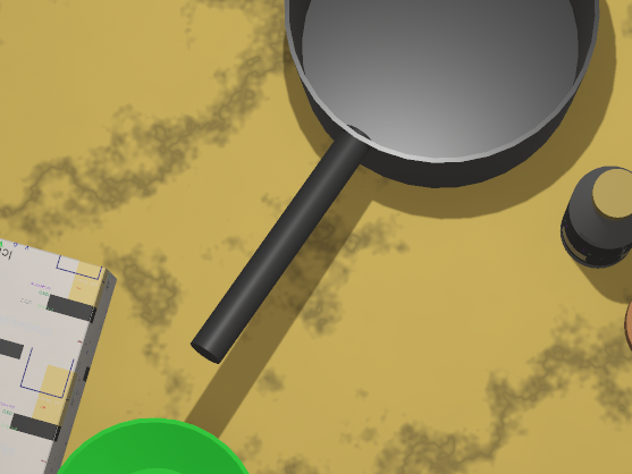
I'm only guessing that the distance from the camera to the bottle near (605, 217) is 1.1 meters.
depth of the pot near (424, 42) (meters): 1.6
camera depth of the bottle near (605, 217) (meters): 1.43
